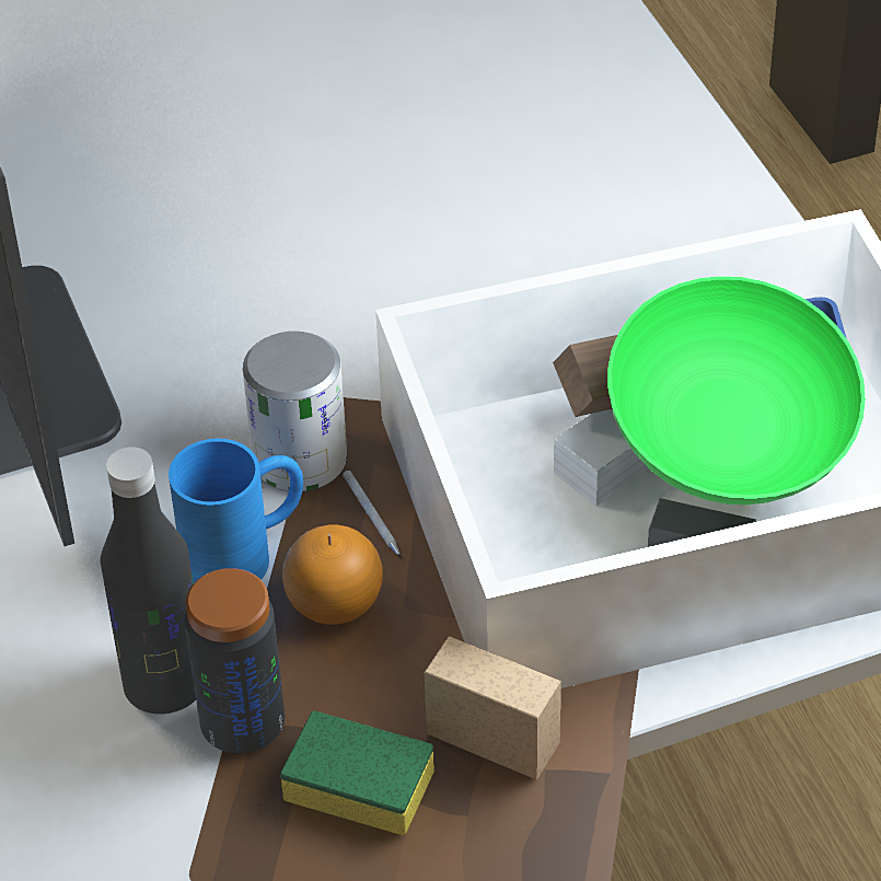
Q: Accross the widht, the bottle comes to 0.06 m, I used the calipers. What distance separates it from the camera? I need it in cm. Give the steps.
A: Actual size ≈ 6.0 cm (from the question)
Edge pixels: (105, 587), (190, 573)
Size in the image = √((190 − 105)² + (587 − 573)²) = 86 px
Focal length ≈ 2500 px
Distance = focal length × actual size ÷ size in the image = 2500 × 6.0 ÷ 86 = 174.4 cm
